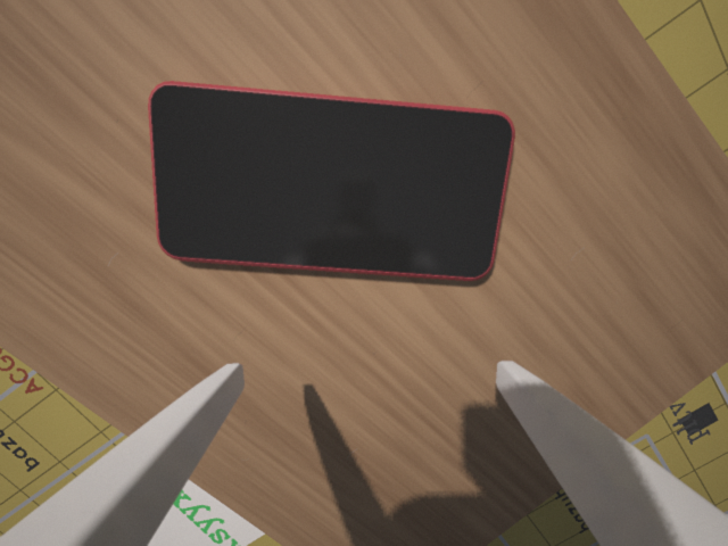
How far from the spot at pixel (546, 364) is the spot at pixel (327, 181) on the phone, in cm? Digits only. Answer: 14.1
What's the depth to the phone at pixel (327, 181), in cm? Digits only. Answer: 13.5
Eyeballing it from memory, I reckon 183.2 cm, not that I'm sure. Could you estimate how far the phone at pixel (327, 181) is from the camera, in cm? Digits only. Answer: 13.5
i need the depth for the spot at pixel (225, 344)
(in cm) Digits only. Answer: 15.9
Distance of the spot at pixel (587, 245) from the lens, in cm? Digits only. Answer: 15.2
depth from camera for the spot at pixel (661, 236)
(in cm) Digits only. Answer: 15.2
